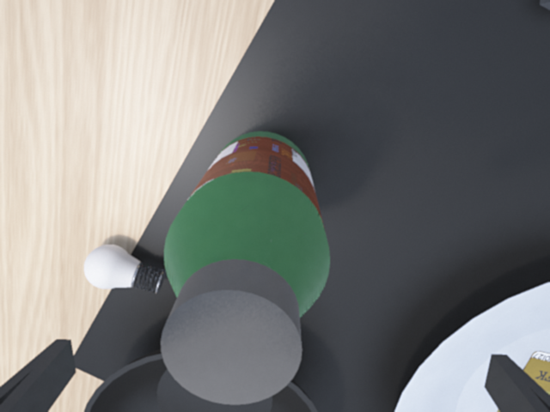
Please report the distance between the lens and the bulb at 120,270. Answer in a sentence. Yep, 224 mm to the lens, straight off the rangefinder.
Along the camera's viewing axis, the bulb at 120,270 is 224 mm out.
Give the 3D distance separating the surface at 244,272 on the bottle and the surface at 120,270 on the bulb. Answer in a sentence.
From the surface at 244,272 on the bottle to the surface at 120,270 on the bulb it is 154 mm.
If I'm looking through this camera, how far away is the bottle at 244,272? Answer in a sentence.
Seen from the camera, the bottle at 244,272 lies at a depth of 95 mm.
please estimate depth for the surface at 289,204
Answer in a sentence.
The surface at 289,204 sits 122 mm from the camera.
